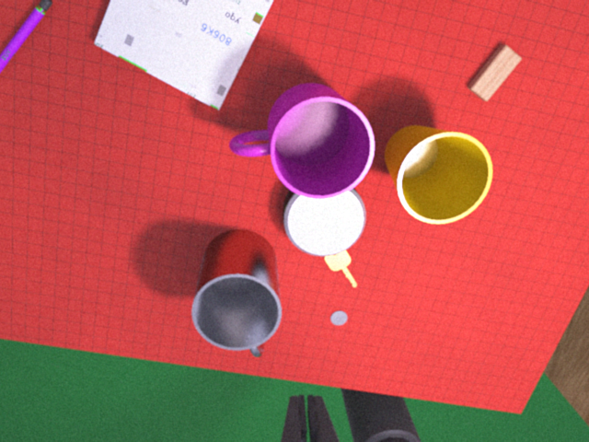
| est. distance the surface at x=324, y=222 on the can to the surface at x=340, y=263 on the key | 77 mm |
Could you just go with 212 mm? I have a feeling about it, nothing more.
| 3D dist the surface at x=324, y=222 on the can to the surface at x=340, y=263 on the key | 77 mm |
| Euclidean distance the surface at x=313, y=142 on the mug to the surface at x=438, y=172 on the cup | 133 mm |
